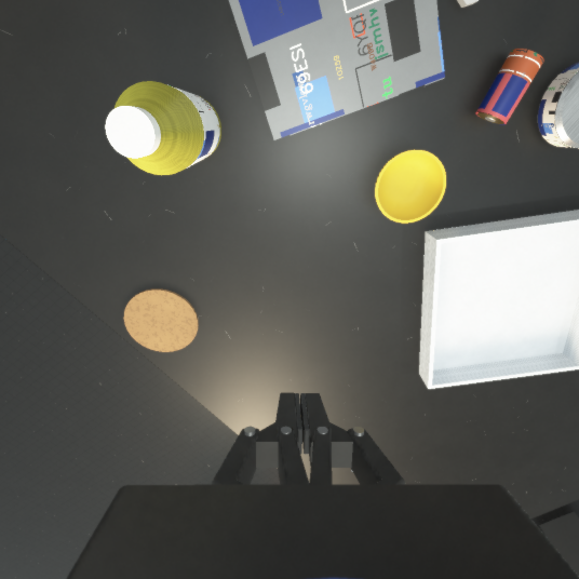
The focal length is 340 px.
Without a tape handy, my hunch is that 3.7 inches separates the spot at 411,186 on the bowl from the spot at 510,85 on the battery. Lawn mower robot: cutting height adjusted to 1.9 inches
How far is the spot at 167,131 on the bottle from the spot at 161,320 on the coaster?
Around 11.8 inches, point to point.

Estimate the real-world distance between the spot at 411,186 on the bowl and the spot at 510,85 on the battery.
roughly 5.1 inches

